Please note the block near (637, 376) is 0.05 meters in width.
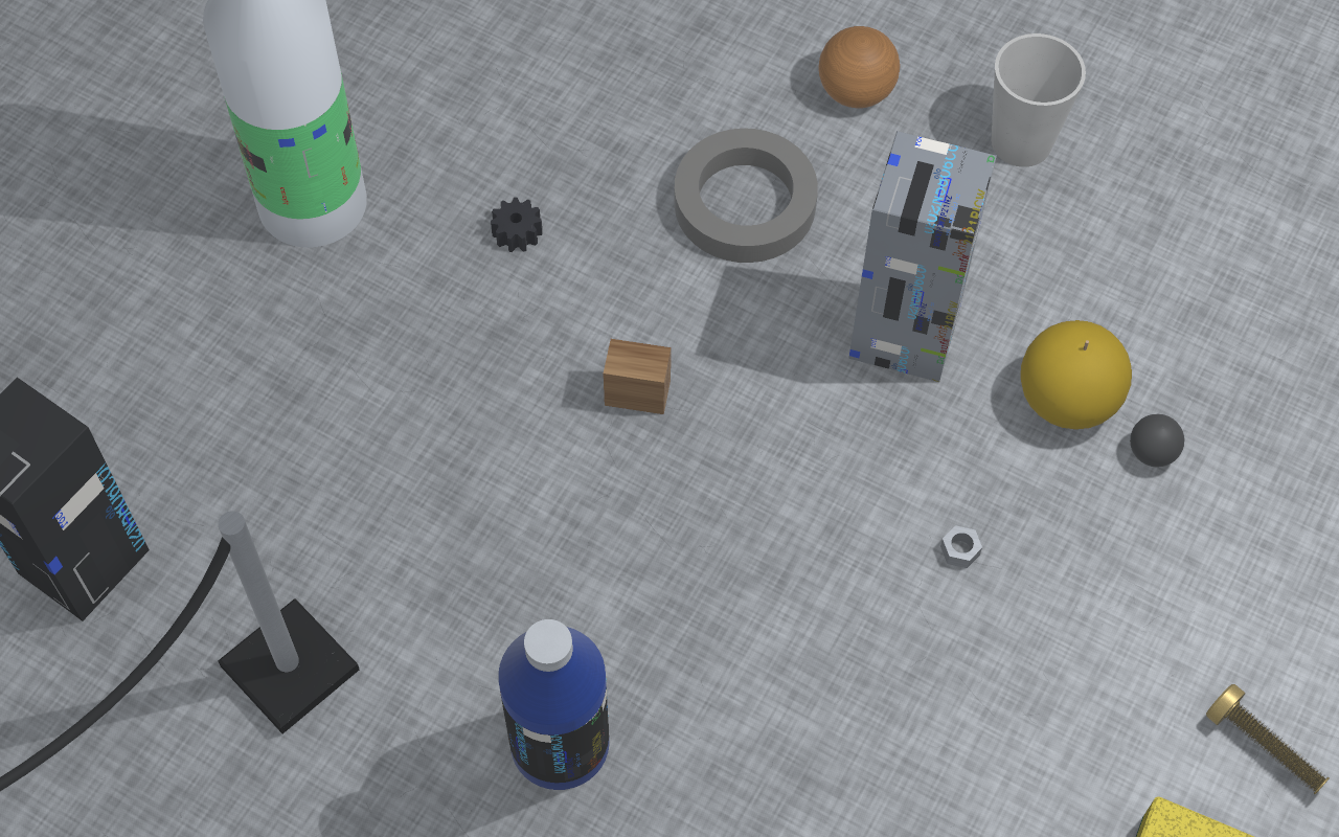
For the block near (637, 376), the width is 0.05 meters.
